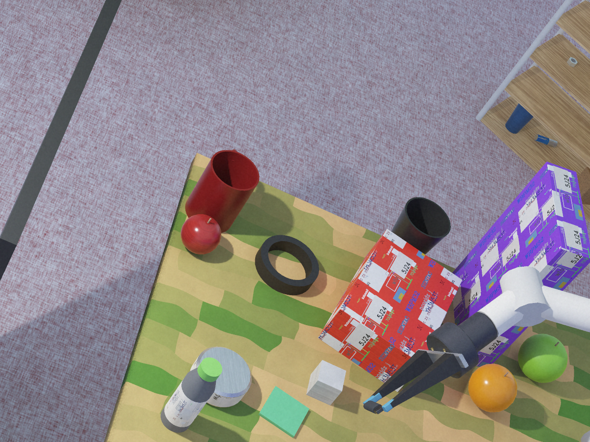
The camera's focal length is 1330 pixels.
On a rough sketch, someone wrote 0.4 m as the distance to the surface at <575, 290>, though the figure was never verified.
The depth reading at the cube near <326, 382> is 1.9 m.
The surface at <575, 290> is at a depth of 3.7 m.
